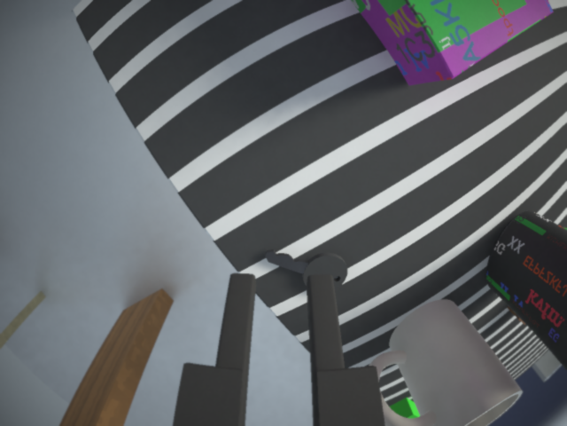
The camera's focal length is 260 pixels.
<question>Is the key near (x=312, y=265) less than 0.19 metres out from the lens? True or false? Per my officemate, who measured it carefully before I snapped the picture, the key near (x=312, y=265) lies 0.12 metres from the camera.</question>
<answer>True.</answer>
